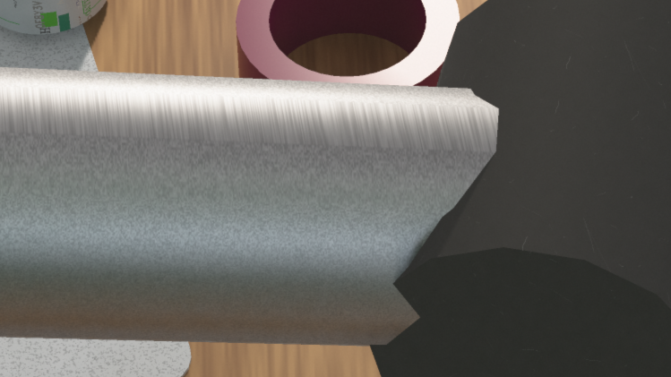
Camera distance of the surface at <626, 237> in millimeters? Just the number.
693
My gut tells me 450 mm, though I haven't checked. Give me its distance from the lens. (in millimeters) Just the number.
693
